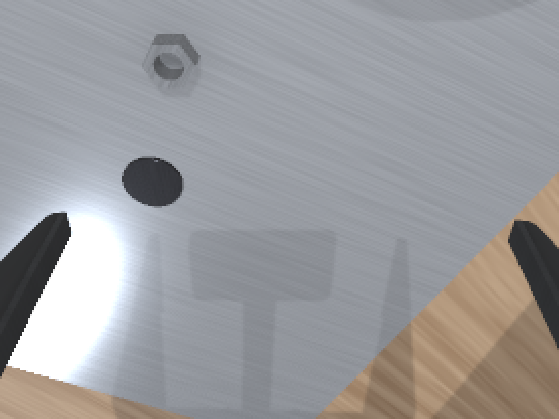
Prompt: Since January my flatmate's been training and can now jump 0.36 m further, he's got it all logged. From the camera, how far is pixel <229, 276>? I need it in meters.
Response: 0.25

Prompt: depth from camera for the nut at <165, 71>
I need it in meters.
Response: 0.18

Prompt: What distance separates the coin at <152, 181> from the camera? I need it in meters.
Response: 0.21

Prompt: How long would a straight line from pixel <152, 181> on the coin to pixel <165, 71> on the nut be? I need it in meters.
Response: 0.05

